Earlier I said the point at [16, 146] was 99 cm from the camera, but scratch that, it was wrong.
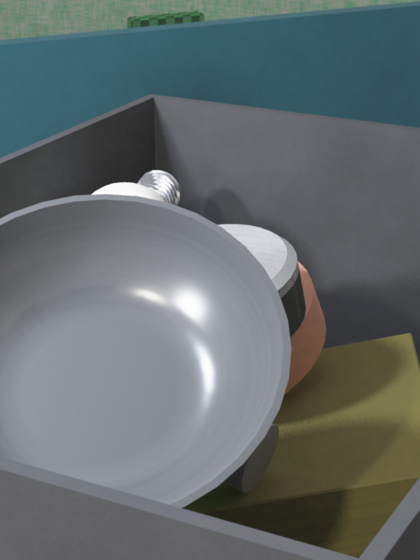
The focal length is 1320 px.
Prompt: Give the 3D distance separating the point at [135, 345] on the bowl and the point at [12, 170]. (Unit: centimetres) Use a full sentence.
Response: The distance from the point at [135, 345] on the bowl to the point at [12, 170] is 17.3 cm.

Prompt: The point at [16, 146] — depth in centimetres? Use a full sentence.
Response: In camera coordinates, the point at [16, 146] has a depth of 117.3 cm.

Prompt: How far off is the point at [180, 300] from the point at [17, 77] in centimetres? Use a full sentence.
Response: Going straight from the point at [17, 77] to the point at [180, 300] covers 66.3 cm.

